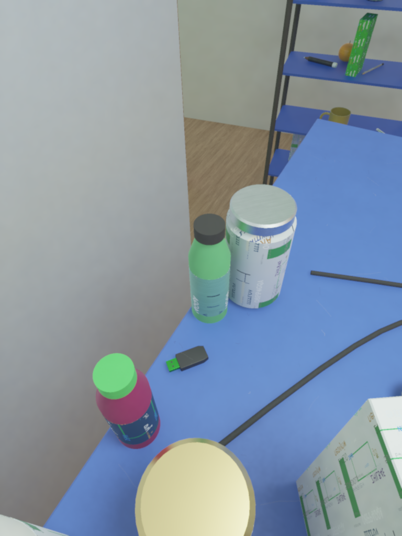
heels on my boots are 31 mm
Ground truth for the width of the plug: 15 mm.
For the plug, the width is 15 mm.
